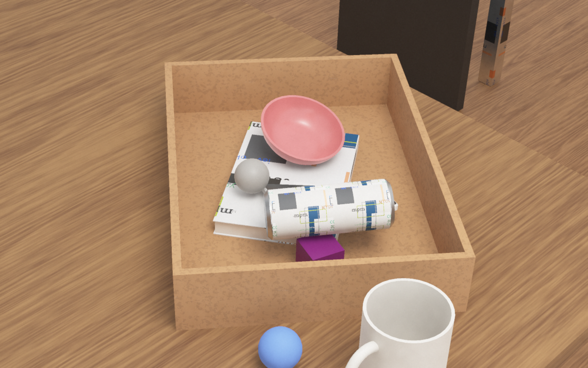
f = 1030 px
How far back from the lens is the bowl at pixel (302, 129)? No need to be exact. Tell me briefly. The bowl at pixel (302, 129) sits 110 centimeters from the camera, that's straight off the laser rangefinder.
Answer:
110 centimeters, as you mentioned.
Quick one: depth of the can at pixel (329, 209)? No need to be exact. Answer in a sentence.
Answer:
That's 93 centimeters.
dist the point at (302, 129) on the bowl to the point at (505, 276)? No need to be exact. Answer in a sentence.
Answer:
I get 27 centimeters.
